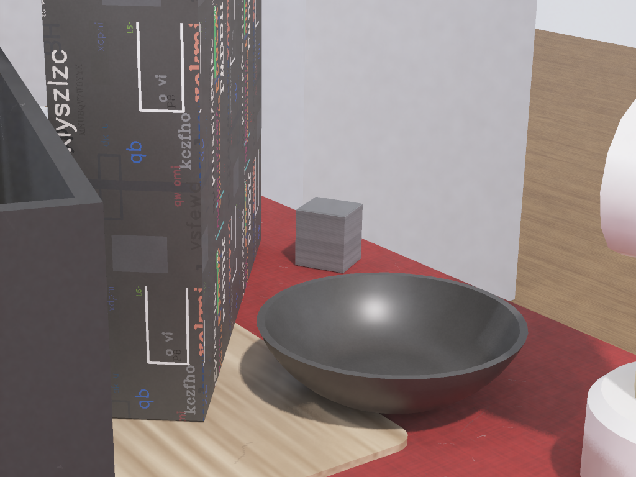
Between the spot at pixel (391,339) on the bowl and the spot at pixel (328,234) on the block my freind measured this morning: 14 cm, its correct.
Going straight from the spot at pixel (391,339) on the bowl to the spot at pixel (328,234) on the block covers 14 cm.
